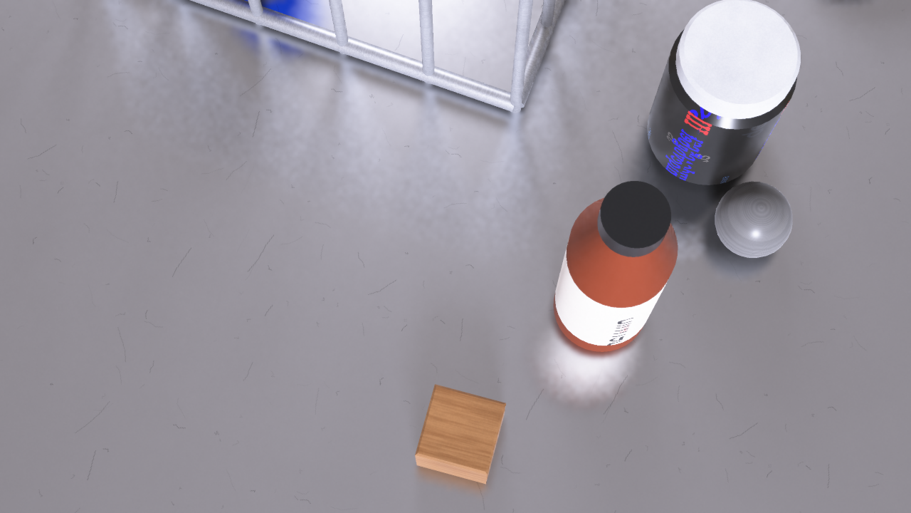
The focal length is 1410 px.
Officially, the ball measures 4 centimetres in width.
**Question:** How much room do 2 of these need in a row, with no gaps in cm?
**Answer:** 8 centimetres

